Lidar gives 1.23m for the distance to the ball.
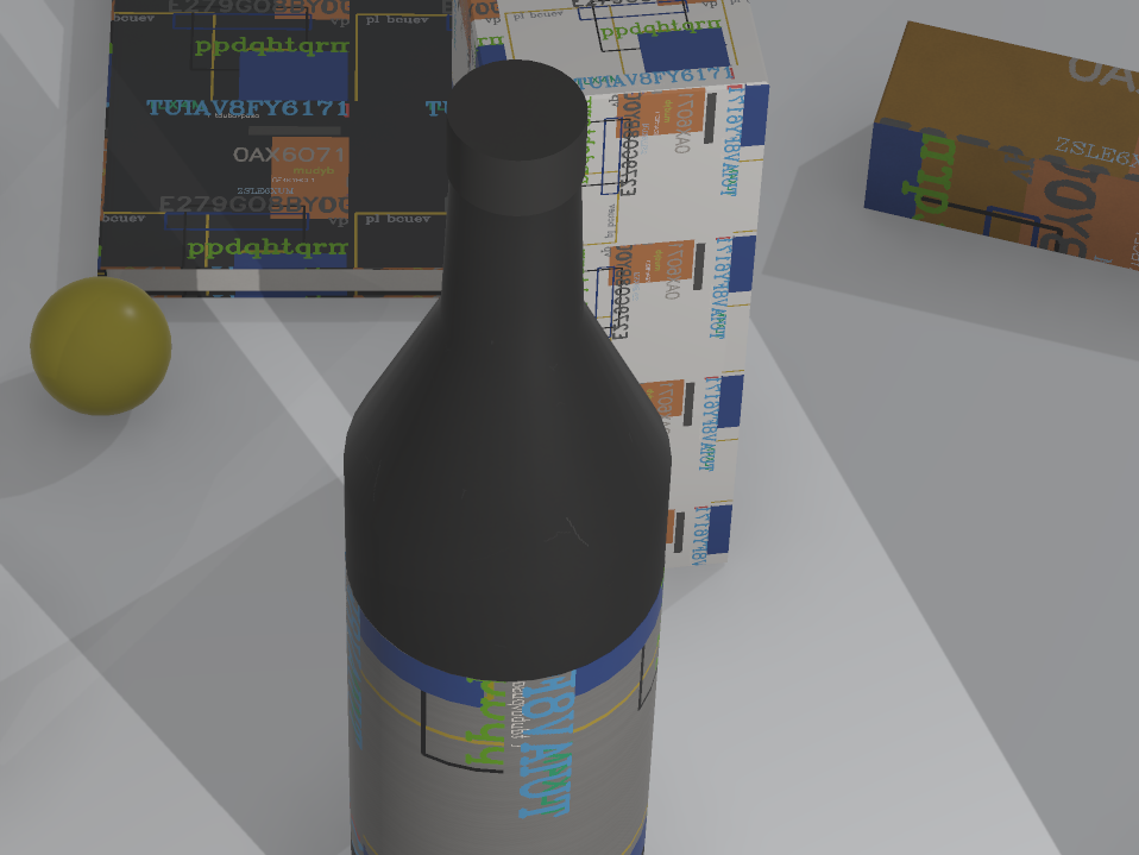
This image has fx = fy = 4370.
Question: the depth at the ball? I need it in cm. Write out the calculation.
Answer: Depth ≈ 123.0 cm (from the question)
No estimate is needed, so the answer is 123.0 cm.
